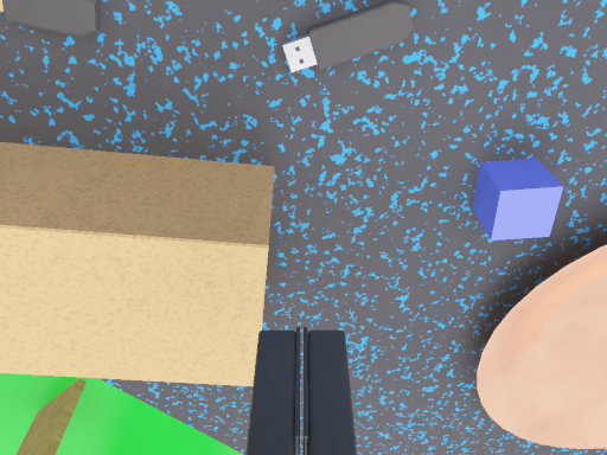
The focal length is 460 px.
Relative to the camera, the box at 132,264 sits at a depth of 7.1 inches.
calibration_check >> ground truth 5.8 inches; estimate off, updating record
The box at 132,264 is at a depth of 5.8 inches.
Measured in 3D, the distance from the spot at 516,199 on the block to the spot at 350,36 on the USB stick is 3.4 inches.
